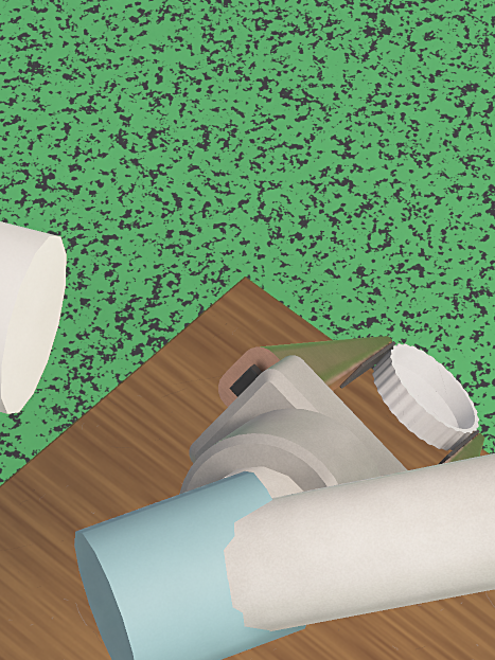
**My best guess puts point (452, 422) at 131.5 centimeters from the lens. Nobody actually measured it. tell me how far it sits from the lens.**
Around 136.4 centimeters.

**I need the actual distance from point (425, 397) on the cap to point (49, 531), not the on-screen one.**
Around 38 centimeters.

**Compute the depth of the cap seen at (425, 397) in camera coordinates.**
Around 136.3 centimeters.

